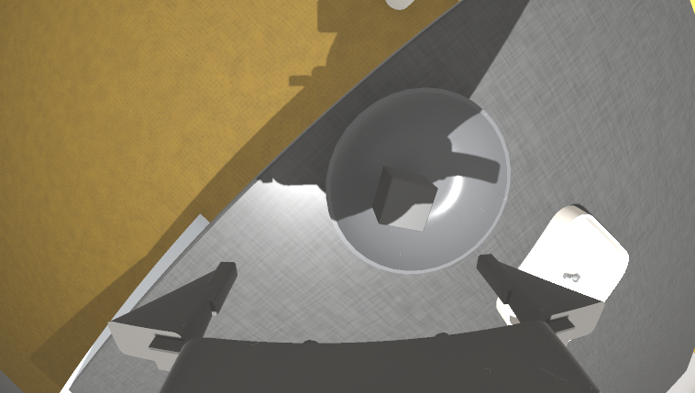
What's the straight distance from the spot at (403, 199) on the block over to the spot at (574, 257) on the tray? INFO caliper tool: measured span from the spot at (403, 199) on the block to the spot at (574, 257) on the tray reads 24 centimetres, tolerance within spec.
24 centimetres.
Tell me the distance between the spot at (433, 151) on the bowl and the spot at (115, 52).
Approx. 127.6 centimetres.
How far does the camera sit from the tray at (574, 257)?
Approx. 28.5 centimetres.
